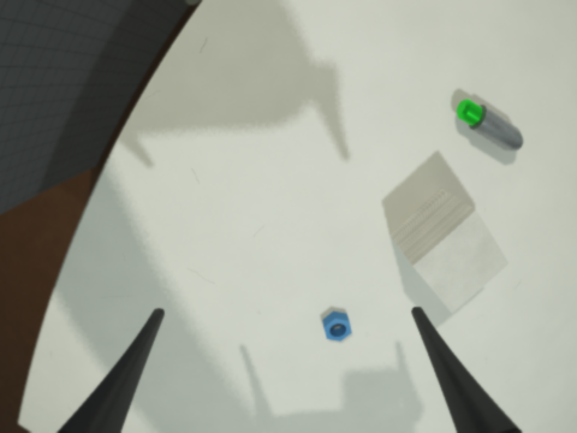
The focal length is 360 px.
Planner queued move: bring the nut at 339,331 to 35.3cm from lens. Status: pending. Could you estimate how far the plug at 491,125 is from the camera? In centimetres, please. The depth is 19.9cm.
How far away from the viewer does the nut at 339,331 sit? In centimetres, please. It's 26.1cm away.
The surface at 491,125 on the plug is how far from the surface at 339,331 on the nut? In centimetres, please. ~18cm
